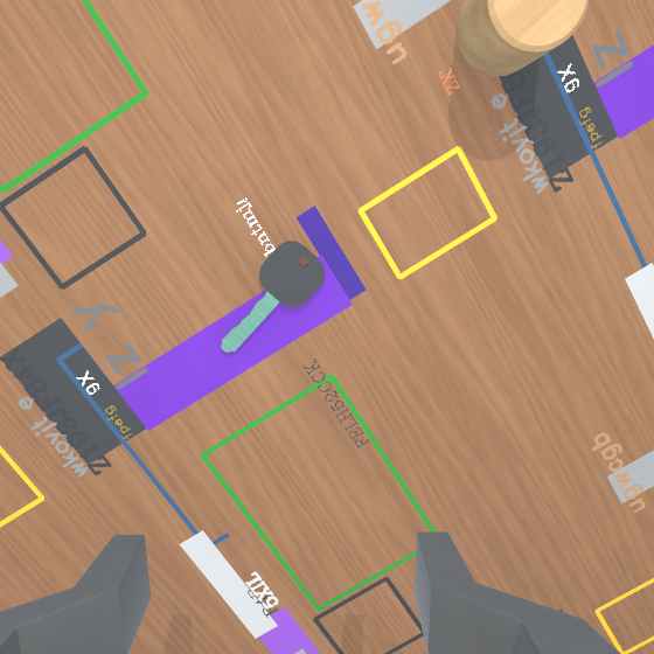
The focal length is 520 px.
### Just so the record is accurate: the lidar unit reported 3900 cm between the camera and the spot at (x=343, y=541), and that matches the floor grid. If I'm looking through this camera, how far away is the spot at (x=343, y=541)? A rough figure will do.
Roughly 25 cm. The 3900 cm figure must have the wrong number or unit.

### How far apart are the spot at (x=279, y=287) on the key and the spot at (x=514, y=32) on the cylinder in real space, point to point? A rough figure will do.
About 12 cm.

